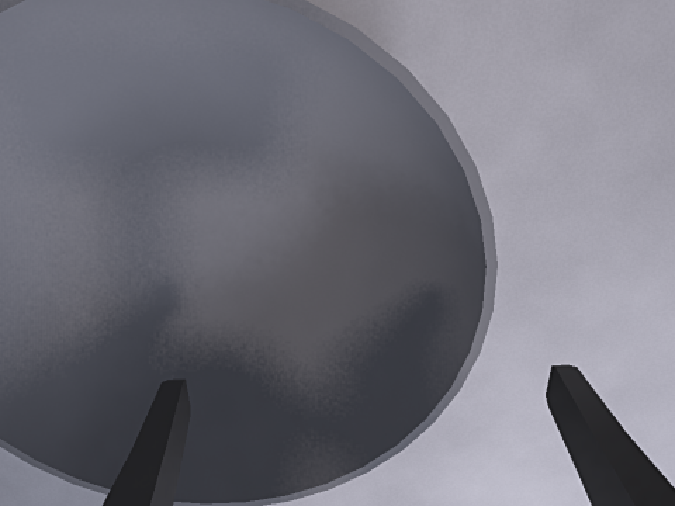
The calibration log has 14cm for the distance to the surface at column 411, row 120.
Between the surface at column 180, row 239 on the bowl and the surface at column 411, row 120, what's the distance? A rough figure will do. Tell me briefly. Straight line: 8cm.
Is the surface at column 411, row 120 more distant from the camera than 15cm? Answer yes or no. no
